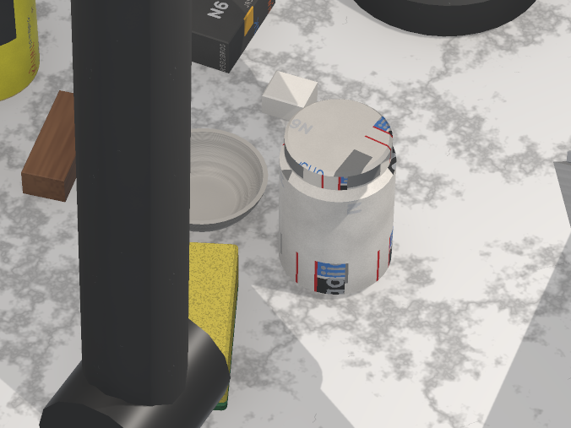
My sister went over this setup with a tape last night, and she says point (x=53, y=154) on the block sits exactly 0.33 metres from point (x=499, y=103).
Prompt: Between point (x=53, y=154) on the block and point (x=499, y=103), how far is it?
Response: 0.33 metres.

